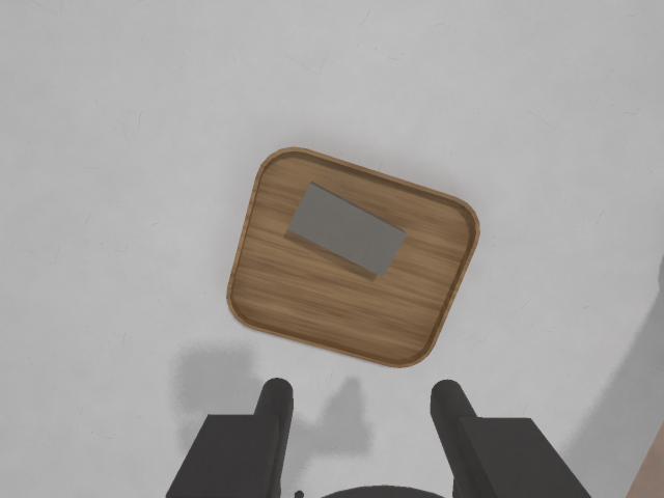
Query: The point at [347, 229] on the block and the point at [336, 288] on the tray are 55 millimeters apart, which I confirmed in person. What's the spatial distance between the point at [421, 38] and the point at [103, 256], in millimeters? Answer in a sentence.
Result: I get 283 millimeters.
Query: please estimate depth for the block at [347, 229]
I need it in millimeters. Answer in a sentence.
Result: It's 264 millimeters away.
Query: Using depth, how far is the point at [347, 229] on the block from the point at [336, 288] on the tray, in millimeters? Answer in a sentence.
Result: I get 55 millimeters.
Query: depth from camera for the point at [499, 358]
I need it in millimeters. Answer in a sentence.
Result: The camera is 316 millimeters from the point at [499, 358].
